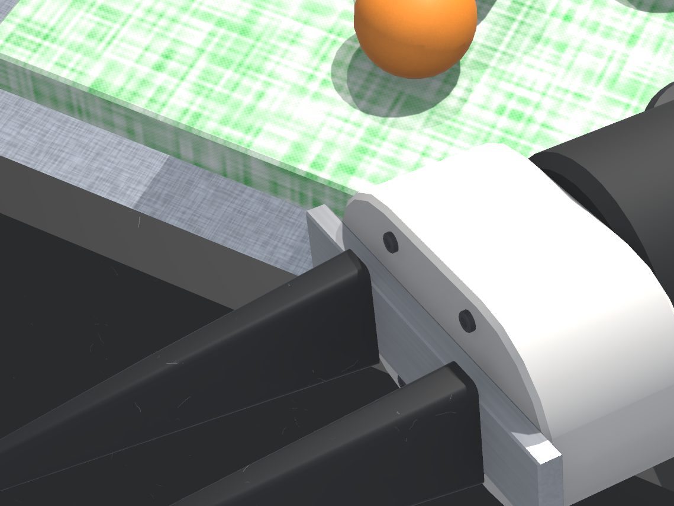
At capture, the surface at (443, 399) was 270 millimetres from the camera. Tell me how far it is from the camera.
270 millimetres

